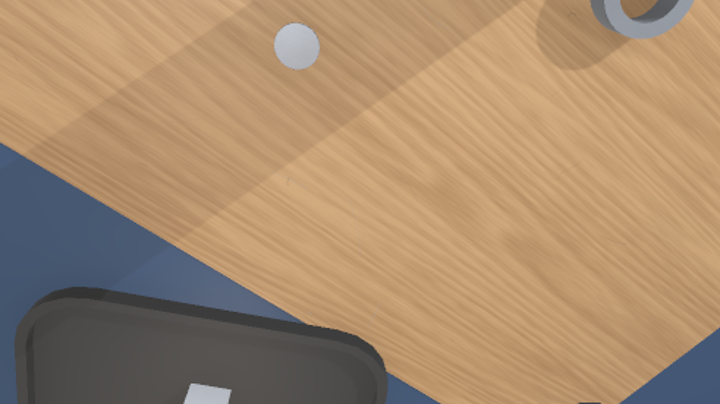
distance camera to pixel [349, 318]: 38.9 centimeters.
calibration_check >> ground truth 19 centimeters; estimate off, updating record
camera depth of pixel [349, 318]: 19 centimeters.
